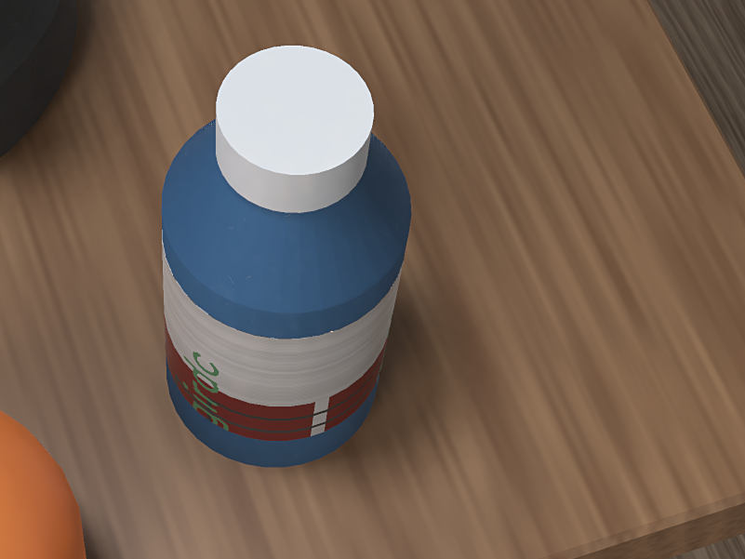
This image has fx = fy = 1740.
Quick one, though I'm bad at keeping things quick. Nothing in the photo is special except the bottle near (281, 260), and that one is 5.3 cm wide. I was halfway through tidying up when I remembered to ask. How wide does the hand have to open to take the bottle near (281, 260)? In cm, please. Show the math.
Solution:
True size = 5.3 cm (your figure)
Answer: 5.3 cm
